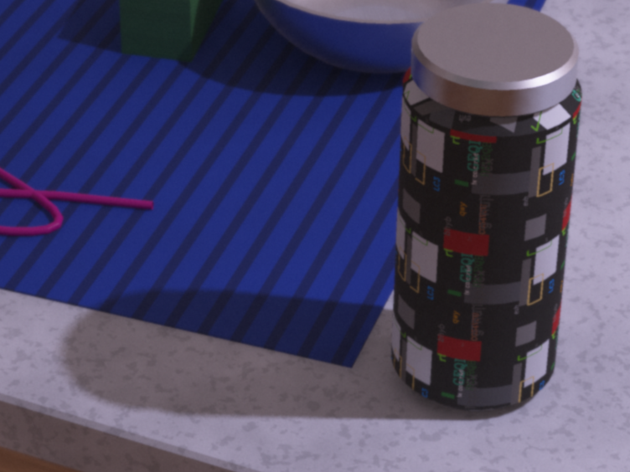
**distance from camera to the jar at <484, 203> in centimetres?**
79.3 cm

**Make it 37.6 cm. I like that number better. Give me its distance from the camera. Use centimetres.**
79.3 cm

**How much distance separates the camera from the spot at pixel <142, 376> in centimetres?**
87.4 cm

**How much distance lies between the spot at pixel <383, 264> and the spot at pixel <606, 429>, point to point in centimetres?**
13.6 cm

